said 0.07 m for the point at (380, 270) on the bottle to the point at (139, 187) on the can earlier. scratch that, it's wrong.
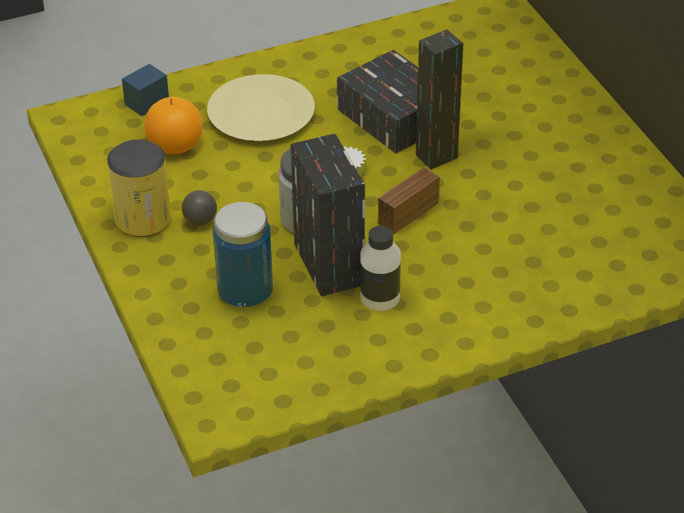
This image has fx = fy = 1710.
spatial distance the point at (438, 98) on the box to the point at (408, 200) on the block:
0.14 m
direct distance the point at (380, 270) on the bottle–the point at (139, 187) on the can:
0.33 m
